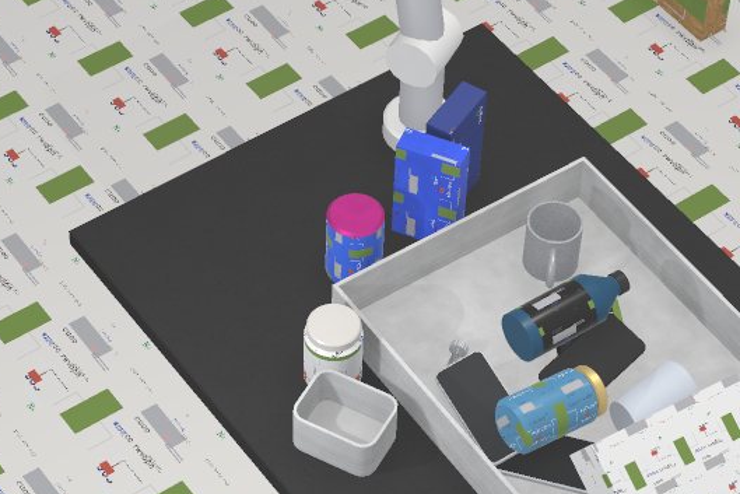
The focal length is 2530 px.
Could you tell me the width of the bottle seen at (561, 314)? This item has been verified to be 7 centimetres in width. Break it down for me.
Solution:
Actual size = 7.0 cm (from the question)
Answer: 7.0 cm
